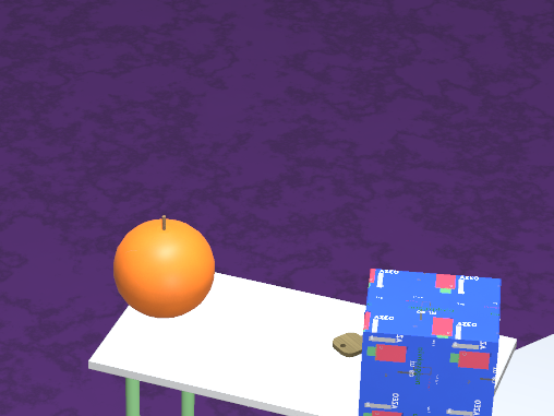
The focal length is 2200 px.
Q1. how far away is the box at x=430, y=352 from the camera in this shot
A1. 1.36 meters.

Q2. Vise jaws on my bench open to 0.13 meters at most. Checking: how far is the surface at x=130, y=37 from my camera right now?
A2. 3.65 meters.

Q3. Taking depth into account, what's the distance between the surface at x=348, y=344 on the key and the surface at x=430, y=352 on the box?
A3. 0.11 meters.

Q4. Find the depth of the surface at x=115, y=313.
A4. 2.98 meters.

